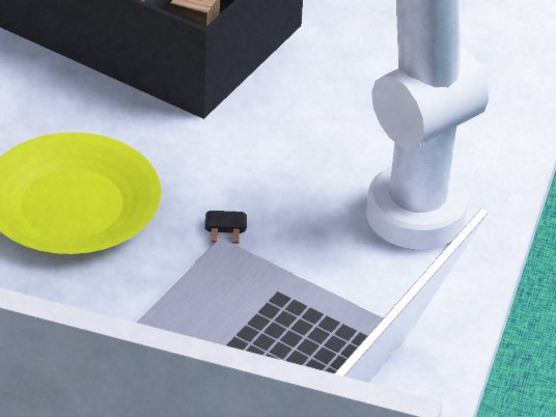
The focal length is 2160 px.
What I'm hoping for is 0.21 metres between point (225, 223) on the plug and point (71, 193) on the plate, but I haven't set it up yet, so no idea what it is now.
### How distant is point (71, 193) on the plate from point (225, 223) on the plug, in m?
0.17 metres

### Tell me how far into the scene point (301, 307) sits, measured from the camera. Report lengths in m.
2.12 metres

